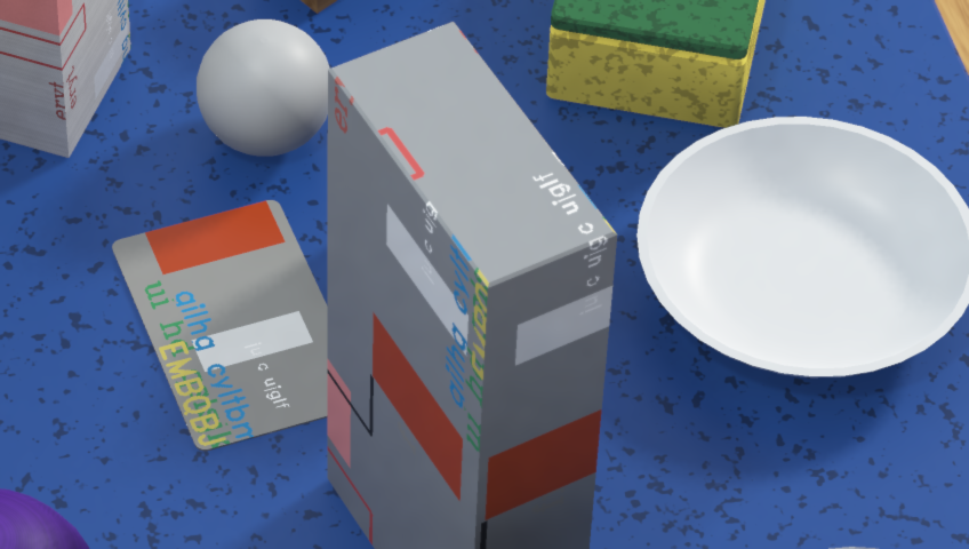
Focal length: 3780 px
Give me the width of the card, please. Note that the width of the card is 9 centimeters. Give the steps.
True size ≈ 9.0 cm, as given
There's nothing to calculate: the width is 9.0 cm.
